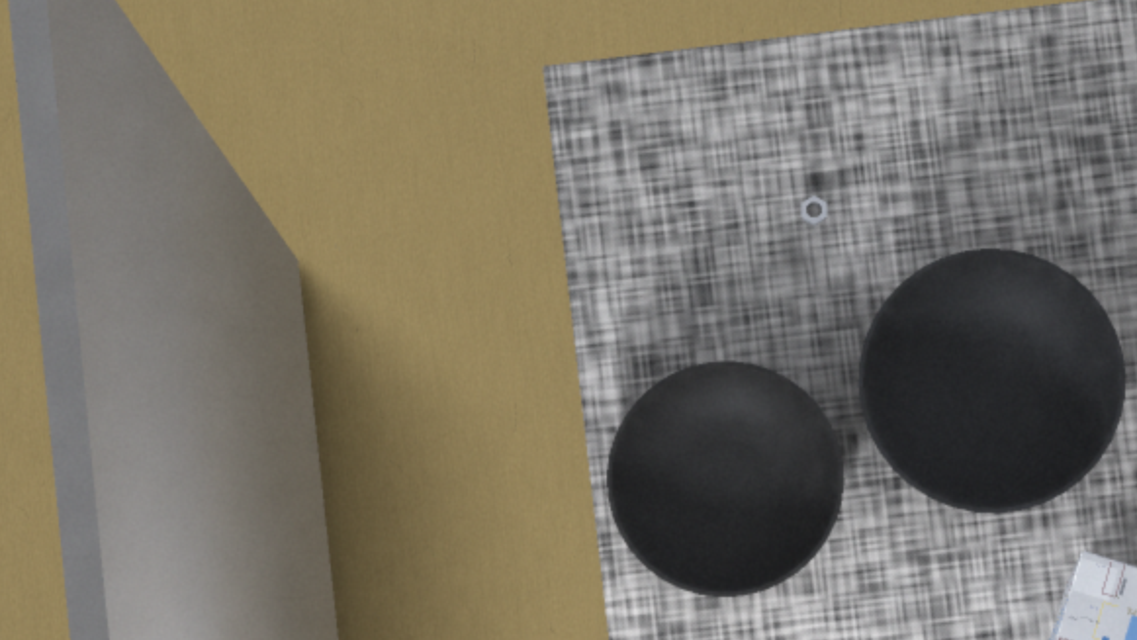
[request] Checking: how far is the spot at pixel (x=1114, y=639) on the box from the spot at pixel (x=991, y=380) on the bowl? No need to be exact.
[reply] Roughly 27 cm.
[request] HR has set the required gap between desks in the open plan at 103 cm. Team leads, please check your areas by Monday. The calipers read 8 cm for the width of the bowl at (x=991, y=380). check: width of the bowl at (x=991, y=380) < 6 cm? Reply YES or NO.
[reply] NO.
